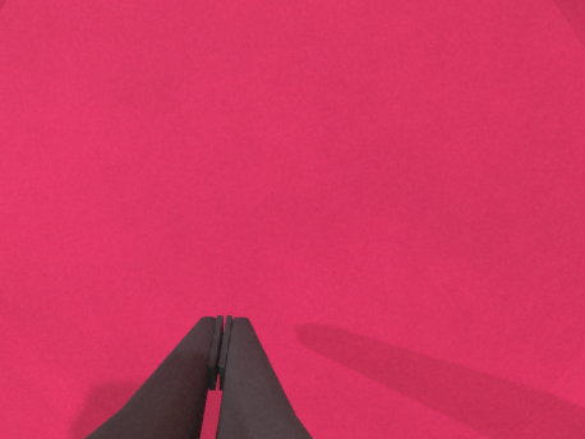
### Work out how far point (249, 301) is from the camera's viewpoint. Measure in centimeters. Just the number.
11.9

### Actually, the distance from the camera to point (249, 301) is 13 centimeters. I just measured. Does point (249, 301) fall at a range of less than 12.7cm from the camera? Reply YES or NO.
NO

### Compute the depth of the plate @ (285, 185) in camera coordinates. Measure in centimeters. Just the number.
11.3

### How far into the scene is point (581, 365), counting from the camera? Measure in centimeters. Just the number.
12.3

